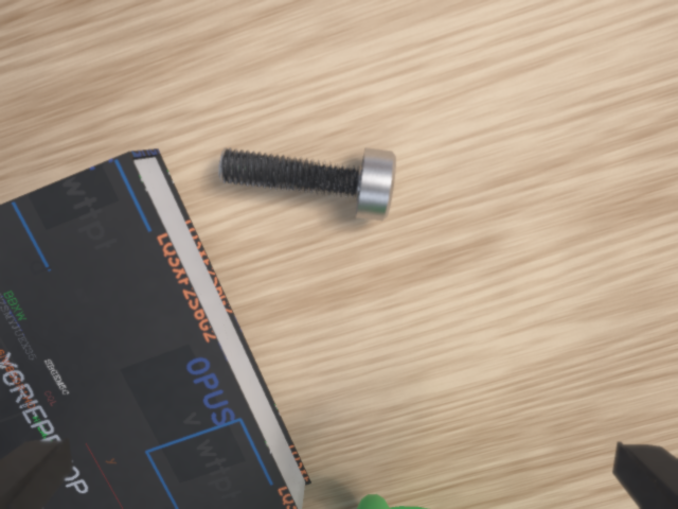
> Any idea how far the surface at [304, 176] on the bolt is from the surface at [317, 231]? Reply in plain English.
Estimated: 0.026 m.
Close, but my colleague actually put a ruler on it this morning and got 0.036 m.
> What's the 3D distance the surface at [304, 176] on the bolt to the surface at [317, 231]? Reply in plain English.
It's 0.036 m, as stated.
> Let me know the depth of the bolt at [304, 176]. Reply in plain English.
0.224 m.
